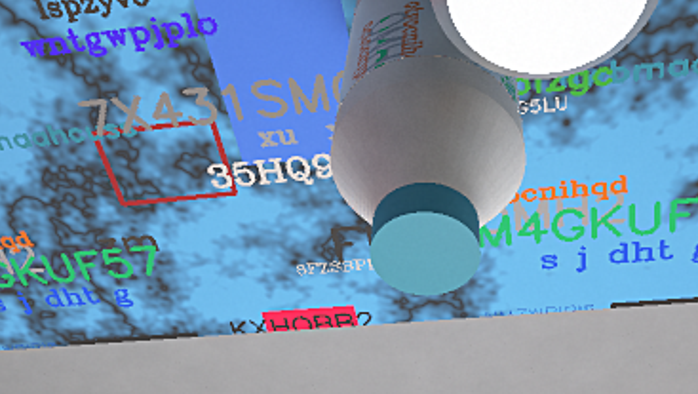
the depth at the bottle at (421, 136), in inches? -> About 10 inches.
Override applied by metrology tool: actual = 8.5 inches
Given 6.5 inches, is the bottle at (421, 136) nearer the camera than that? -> No.
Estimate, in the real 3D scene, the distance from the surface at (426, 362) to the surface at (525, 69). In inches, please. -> About 40.3 inches.
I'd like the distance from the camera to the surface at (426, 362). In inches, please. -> About 46.3 inches.
